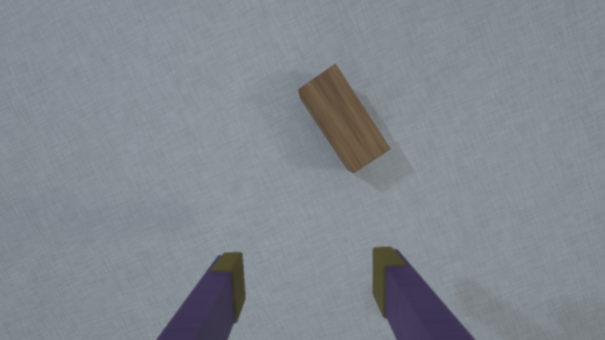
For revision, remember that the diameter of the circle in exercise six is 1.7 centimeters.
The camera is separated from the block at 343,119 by 17.5 centimeters.
